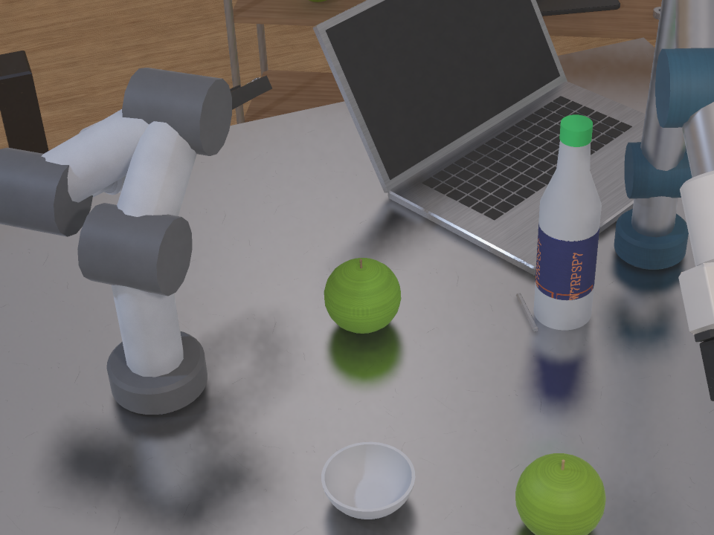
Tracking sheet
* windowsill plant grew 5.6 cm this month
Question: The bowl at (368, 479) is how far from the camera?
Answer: Roughly 120.2 cm from the viewpoint.

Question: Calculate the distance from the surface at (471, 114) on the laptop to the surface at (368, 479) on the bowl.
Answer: About 58.7 cm, straight-line.

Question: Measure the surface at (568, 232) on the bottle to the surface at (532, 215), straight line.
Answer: Somewhere around 21.6 cm.

